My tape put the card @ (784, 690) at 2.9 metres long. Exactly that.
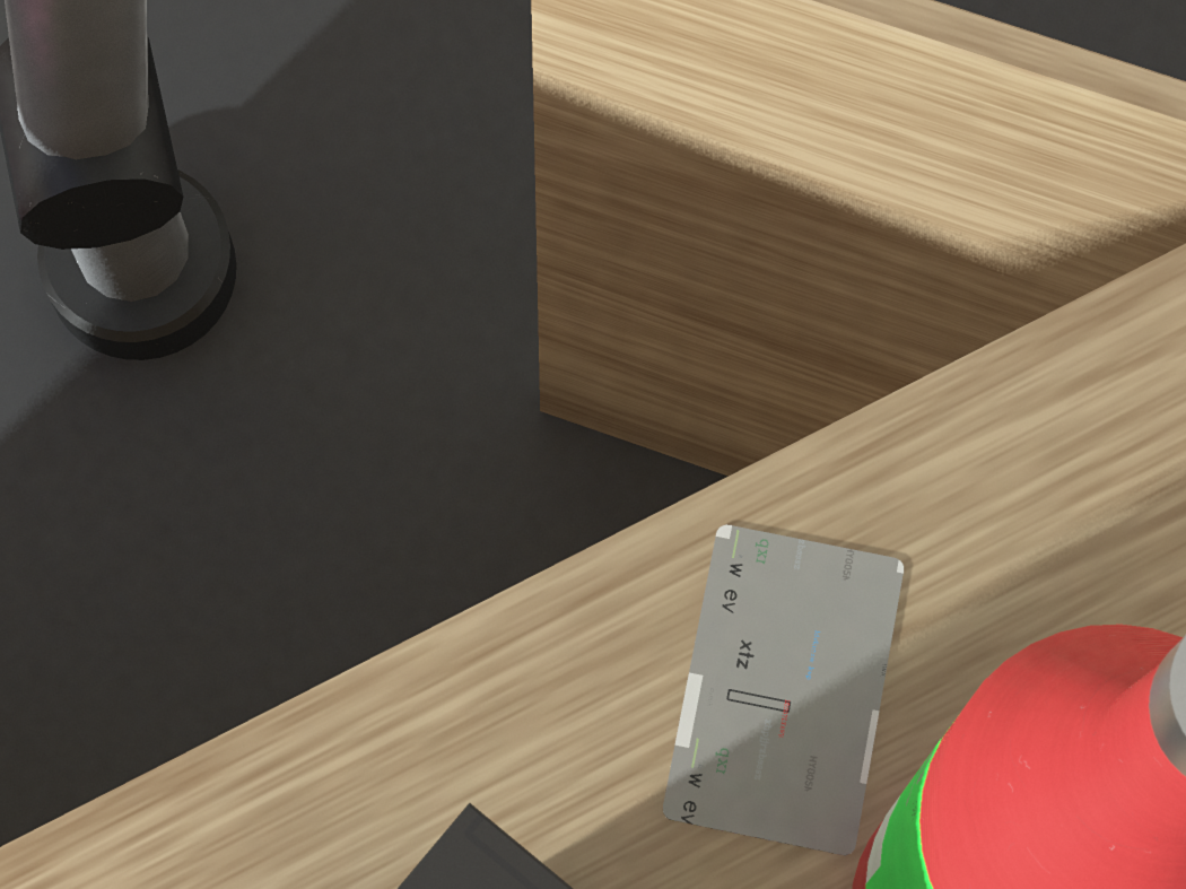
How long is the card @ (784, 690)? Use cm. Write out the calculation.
2.9 metres can't be right, so I'll go by the picture.
Distance ≈ 76.7 cm
Edges: (757, 837), (814, 542)
Apparent span = √((814 − 757)² + (837 − 542)²) = 300 px
Focal length ≈ 2740 px
Real span = distance × apparent span / focal length = 76.7 × 300 / 2740 = 8.4 cm
